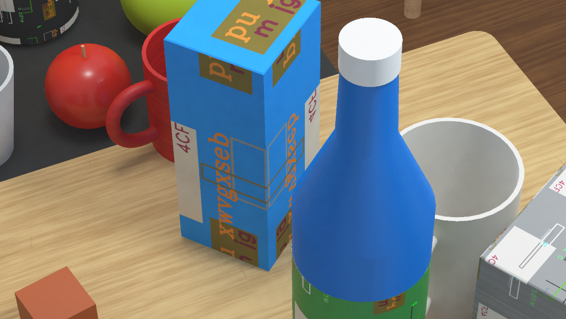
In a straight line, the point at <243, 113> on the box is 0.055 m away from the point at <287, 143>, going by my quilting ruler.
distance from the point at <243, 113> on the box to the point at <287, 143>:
0.055 m
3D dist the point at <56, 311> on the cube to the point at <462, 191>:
0.276 m
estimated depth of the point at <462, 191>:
0.988 m
